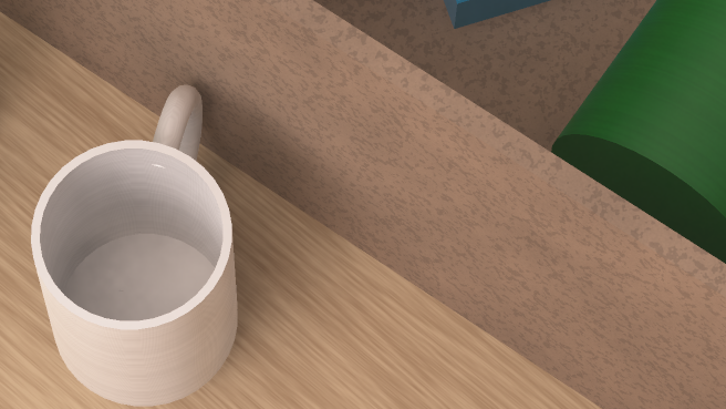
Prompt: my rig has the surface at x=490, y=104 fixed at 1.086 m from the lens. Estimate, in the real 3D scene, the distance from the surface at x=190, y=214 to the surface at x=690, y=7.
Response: 0.192 m.

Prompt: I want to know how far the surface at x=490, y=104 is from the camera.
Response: 1.086 m.

